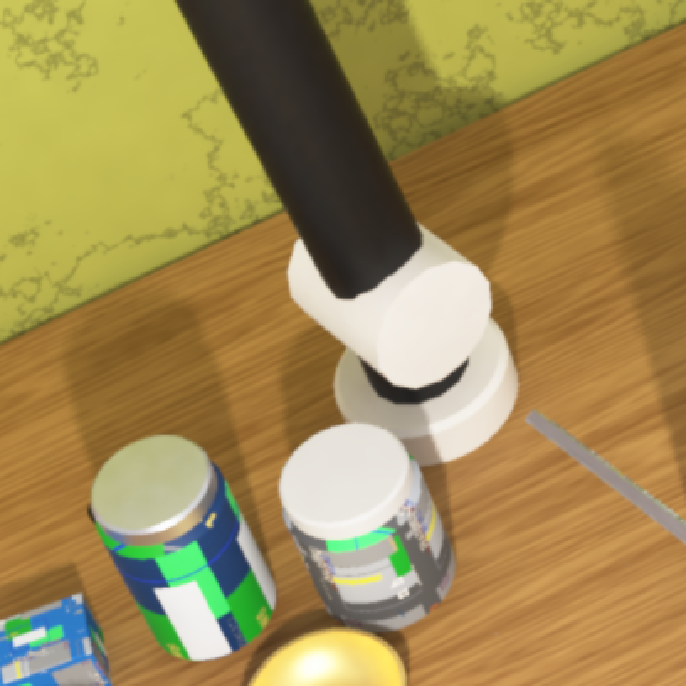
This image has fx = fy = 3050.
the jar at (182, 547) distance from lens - 5.6 ft.
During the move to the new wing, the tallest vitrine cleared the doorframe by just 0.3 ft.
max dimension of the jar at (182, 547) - 0.5 ft.
